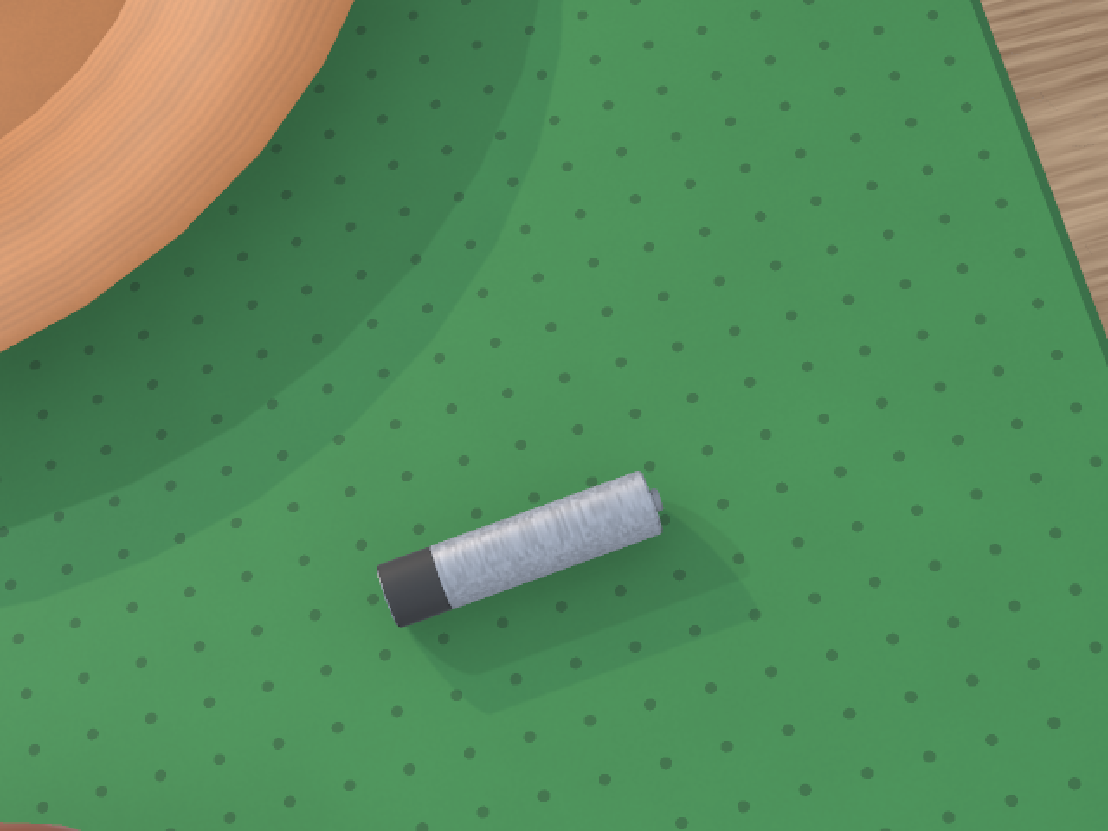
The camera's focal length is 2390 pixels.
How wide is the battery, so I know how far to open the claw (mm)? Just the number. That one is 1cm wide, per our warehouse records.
10
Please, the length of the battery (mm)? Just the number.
44
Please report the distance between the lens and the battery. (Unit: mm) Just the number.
362
